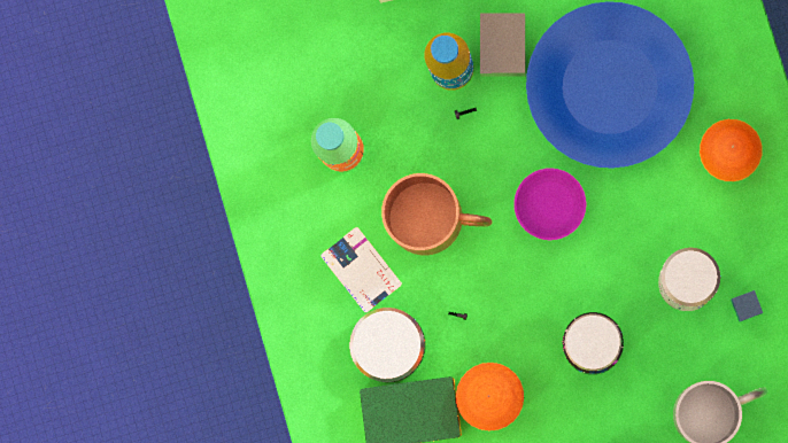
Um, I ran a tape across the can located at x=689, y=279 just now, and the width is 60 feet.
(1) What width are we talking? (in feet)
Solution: About 0.2 feet, going by the photo. Is 60 feet a typo?
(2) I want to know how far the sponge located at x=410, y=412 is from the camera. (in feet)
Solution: 9.6 feet or so.
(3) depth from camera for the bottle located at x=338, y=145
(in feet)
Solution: I'd estimate 9.3 feet.
